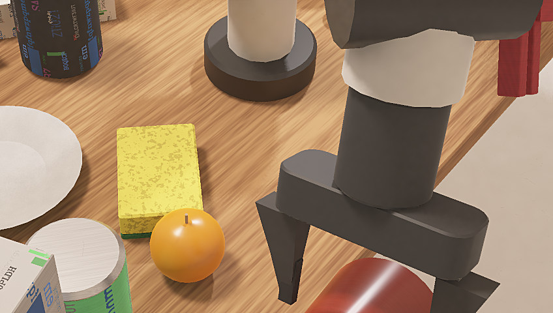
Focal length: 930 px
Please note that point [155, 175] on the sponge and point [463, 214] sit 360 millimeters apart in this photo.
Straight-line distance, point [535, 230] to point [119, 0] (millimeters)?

1117

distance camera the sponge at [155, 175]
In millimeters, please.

813

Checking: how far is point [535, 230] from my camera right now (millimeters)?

1853

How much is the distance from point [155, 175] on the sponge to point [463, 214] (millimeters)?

360

